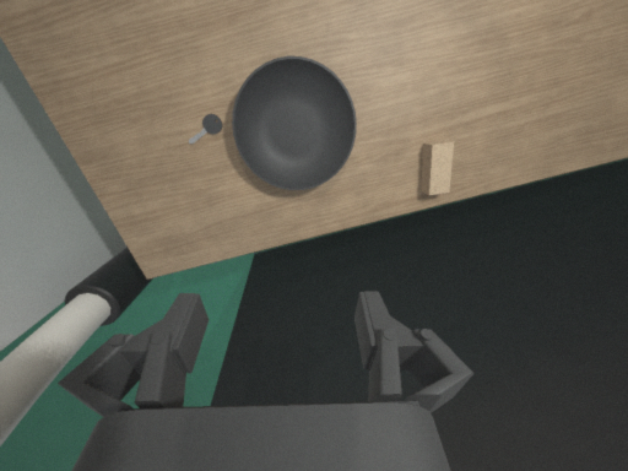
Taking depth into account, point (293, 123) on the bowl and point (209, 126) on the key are 12.2 centimeters apart.
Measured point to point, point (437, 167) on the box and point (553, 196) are 103.4 centimeters apart.
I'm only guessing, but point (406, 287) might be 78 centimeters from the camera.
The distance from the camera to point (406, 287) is 78.2 centimeters.
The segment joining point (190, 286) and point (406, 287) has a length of 104.3 centimeters.
